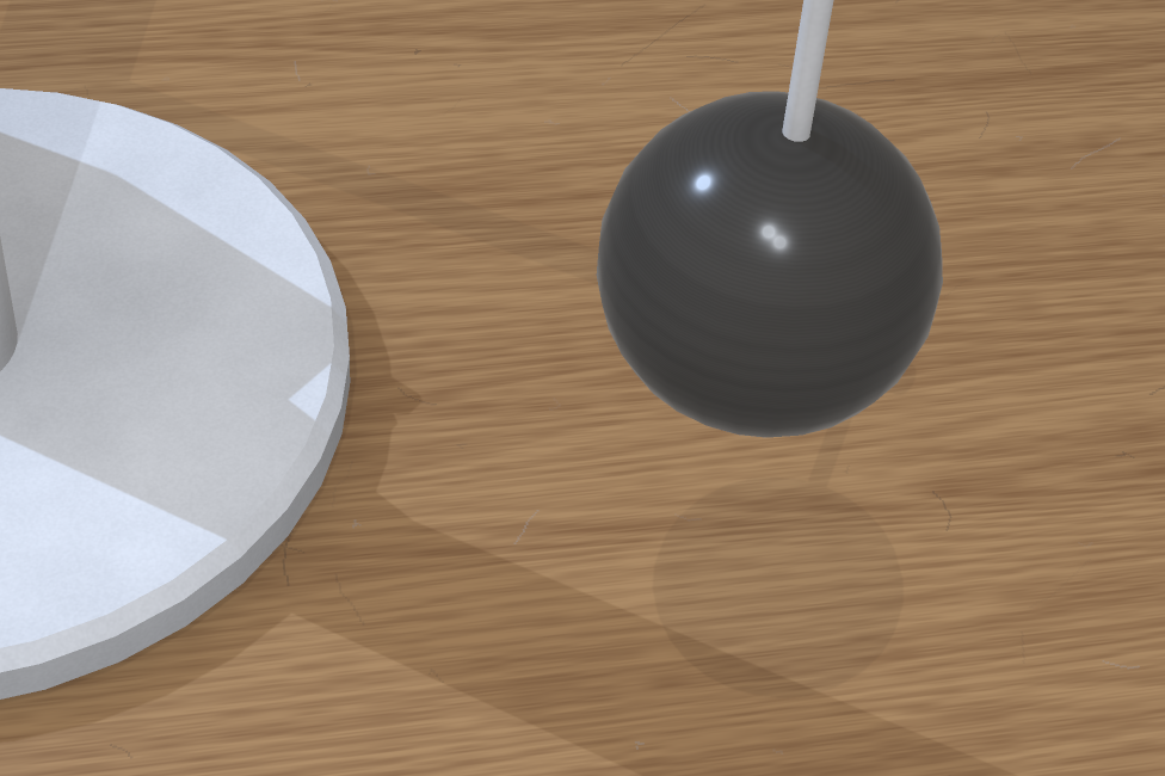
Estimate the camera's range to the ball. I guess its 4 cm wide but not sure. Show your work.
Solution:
Physical size ≈ 4.1 cm
Opposite edges: (597, 263), (941, 263)
Size in the image = 941 − 597 = 344 px
Focal length ≈ 2270 px
Depth = focal length × physical size / size in the image = 2270 × 4.1 / 344 = 27.1 cm
